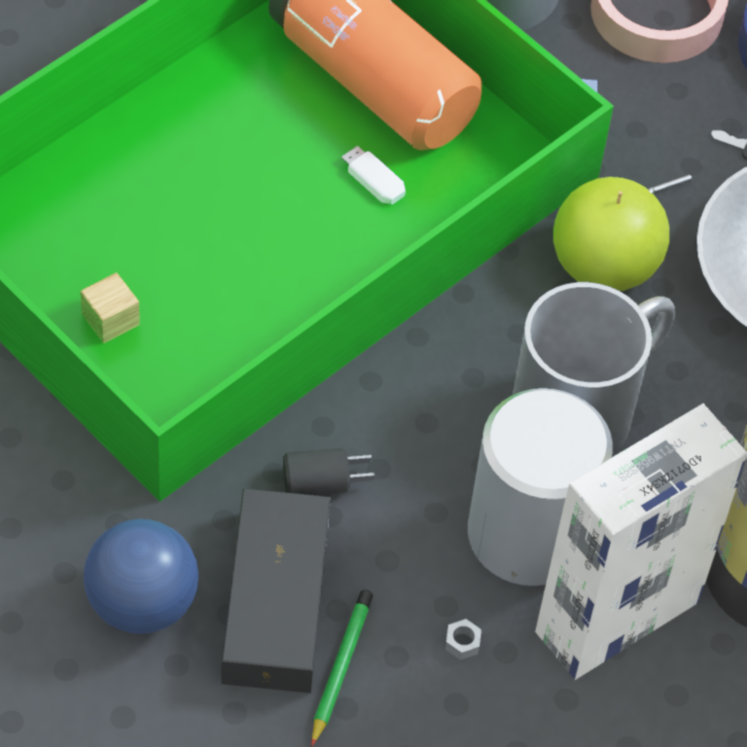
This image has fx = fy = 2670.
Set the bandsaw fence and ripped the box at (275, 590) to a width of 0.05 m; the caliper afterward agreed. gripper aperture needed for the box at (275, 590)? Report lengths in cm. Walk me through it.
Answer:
Physical size = 5.0 cm (given)
So the width is 5.0 cm.
